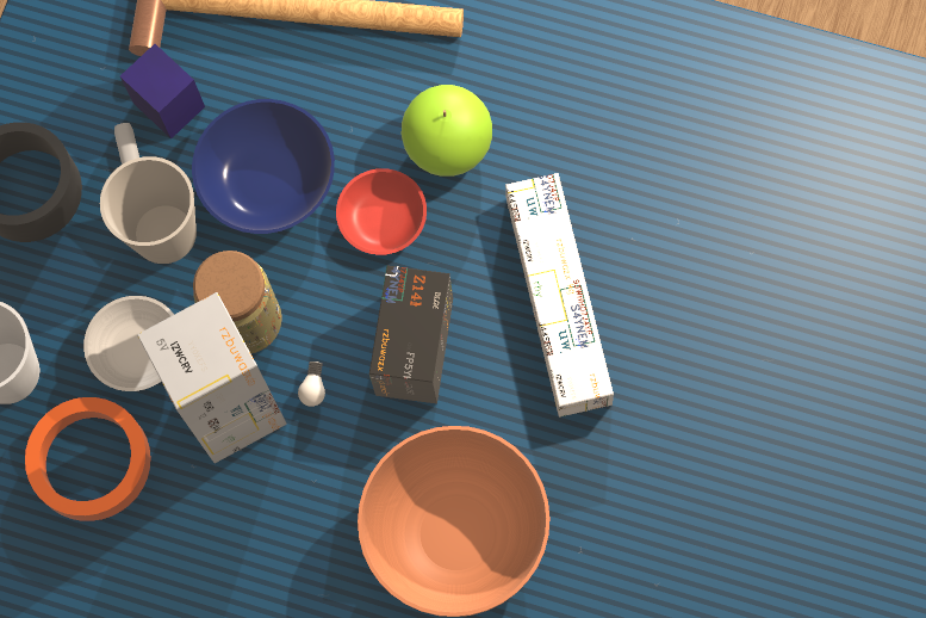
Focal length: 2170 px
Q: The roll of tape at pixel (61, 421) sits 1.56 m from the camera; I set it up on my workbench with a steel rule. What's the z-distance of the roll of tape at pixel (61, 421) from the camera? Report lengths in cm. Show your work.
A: Depth = 156.0 cm, as given
Answer: 156.0 cm
